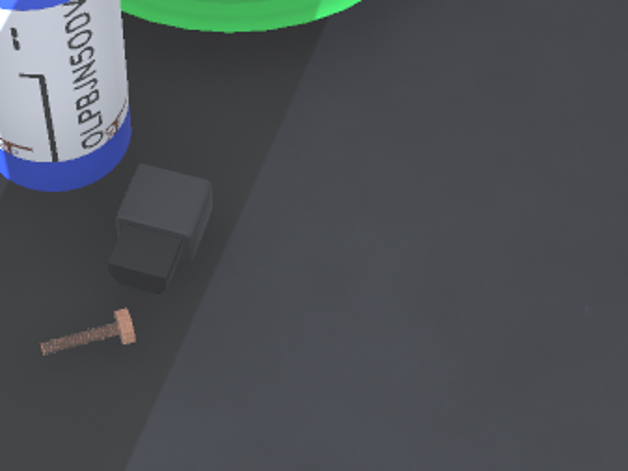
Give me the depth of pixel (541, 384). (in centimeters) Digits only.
40.2
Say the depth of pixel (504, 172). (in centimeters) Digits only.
44.1
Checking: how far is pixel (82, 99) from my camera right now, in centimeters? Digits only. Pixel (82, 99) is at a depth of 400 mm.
40
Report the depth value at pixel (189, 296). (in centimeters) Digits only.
41.3
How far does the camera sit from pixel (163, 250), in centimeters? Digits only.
40.6
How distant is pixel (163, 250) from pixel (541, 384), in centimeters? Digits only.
11.2
